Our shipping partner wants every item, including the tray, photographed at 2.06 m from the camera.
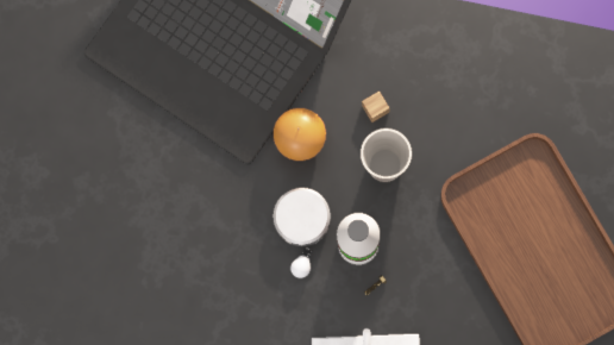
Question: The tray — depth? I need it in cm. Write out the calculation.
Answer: Real size ≈ 19.2 cm
Edge pixels: (485, 279), (595, 216)
Apparent size = √((595 - 485)² + (279 - 216)²) = 127 px
Focal length ≈ 1450 px
Depth = focal length × real size / apparent size = 1450 × 19.2 / 127 = 219.2 cm
